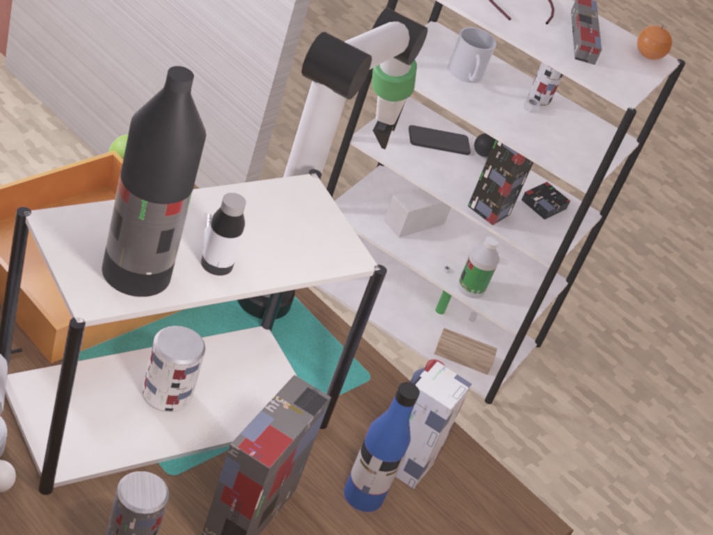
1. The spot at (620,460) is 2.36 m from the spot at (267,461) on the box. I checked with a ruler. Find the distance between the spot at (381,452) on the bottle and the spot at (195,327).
0.57 m
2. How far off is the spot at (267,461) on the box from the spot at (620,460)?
2.36 m
